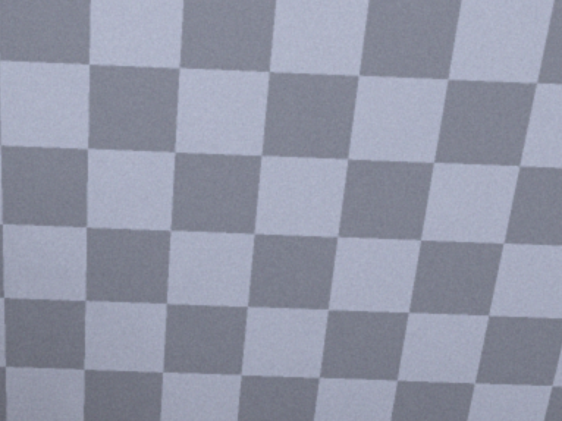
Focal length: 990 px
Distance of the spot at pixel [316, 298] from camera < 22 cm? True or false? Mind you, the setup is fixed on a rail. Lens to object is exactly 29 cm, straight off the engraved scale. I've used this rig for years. false
